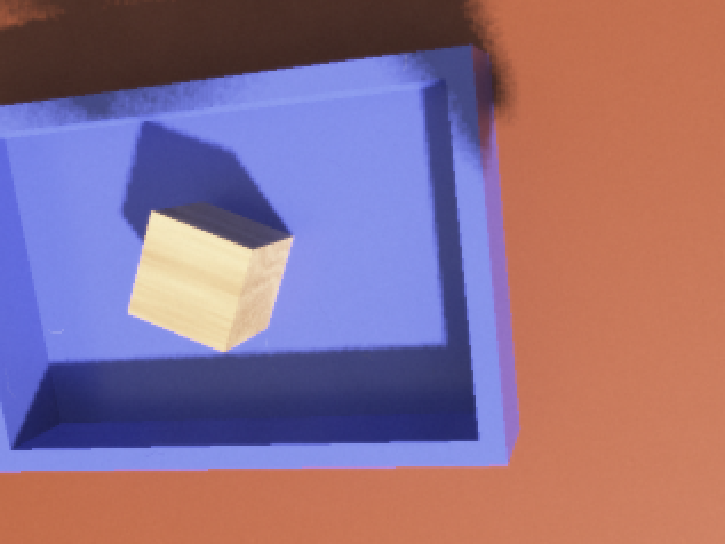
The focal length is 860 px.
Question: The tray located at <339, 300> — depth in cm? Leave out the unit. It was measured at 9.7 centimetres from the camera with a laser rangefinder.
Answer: 9.7

